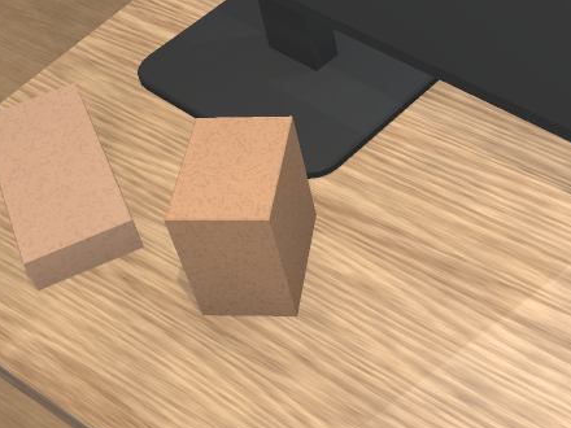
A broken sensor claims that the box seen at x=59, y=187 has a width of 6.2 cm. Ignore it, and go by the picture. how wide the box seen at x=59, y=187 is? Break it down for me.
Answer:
Distance from the camera ≈ 75.4 cm
Endpoints: (6, 205), (108, 163)
Apparent size = √((108 − 6)² + (205 − 163)²) = 110 px
Focal length ≈ 1040 px
Real size = distance from the camera × apparent size ÷ focal length = 75.4 × 110 ÷ 1040 = 8.0 cm
